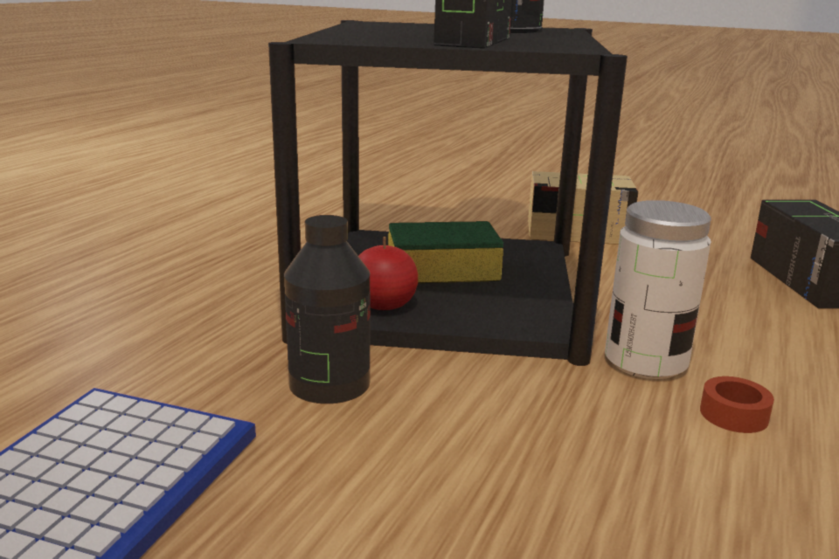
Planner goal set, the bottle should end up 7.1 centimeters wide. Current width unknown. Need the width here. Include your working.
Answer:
Distance ≈ 55.2 cm
Edges: (286, 309), (370, 309)
Apparent span = 370 - 286 = 84 px
Focal length ≈ 770 px
Actual span = distance × apparent span / focal length = 55.2 × 84 / 770 = 6.0 cm
